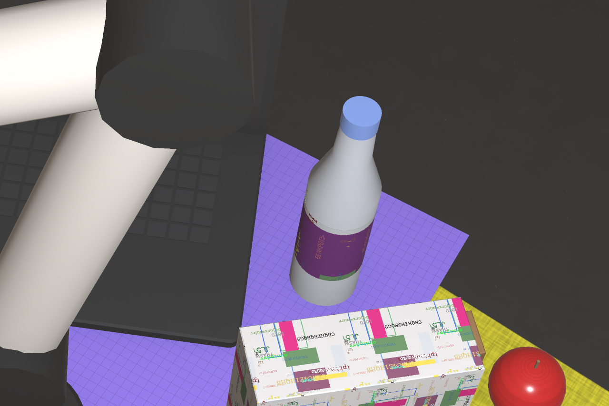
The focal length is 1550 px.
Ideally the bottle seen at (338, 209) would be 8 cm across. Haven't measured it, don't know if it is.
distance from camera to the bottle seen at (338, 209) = 123 cm
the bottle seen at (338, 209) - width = 6 cm
